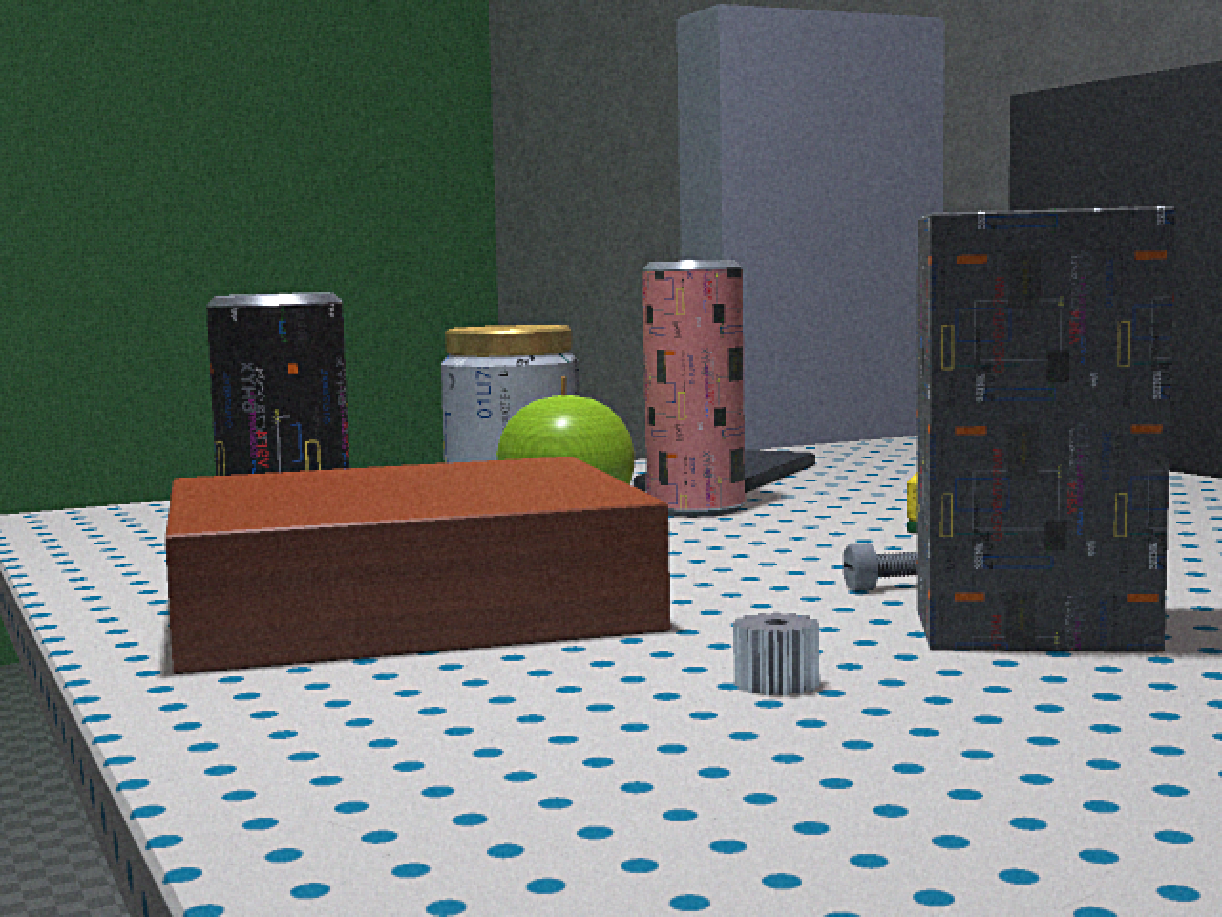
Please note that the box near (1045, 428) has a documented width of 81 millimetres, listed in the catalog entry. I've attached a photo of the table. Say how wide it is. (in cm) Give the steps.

Real size = 8.1 cm (from the question)
Answer: 8.1 cm
